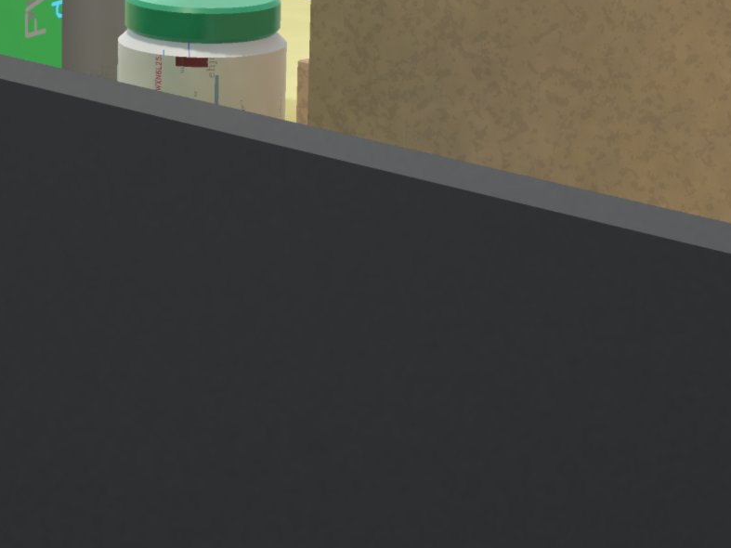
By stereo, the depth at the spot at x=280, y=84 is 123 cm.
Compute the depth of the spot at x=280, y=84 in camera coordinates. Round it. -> 123 cm
